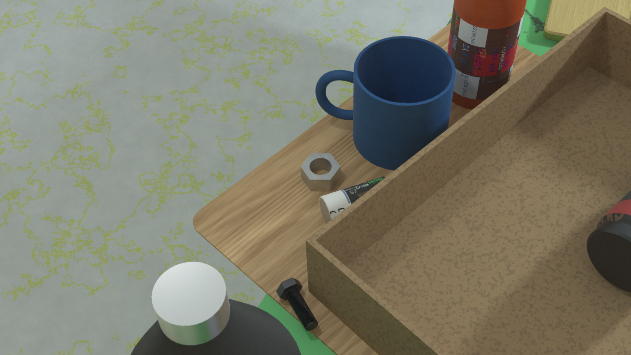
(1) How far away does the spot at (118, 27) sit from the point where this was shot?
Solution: 2.082 m, roughly.
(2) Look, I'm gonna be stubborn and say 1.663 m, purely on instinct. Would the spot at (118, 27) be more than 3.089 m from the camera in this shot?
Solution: no
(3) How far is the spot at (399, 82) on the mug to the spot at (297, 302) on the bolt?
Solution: My estimate is 0.258 m.
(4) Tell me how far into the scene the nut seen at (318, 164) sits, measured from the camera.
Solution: Depth: 0.765 m.
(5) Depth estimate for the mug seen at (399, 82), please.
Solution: Roughly 0.8 m from the viewpoint.
